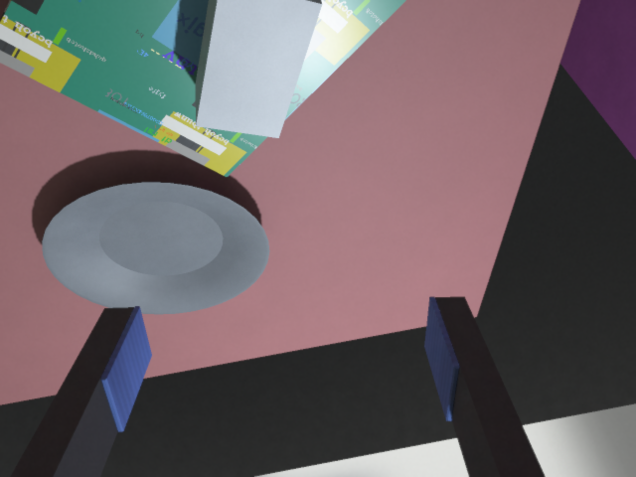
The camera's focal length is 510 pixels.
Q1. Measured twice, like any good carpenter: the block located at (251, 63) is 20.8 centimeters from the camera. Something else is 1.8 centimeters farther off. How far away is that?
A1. That would be 22.6 centimeters.

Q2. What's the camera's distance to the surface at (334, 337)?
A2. It's 52.3 centimeters away.

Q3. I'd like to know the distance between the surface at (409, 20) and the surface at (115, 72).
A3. 14.6 centimeters

